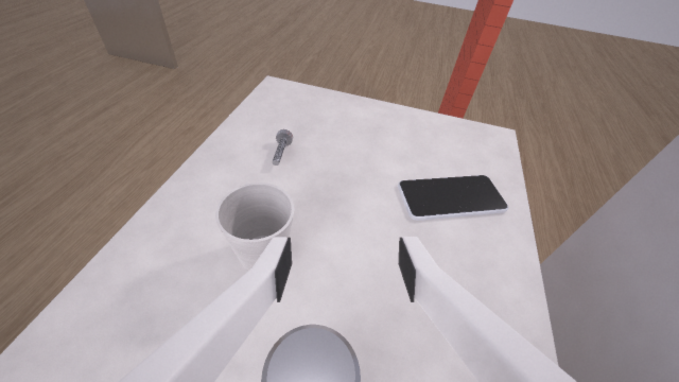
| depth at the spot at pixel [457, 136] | 614 millimetres |
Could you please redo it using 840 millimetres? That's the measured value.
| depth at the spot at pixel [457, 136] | 840 millimetres |
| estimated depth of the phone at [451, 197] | 667 millimetres |
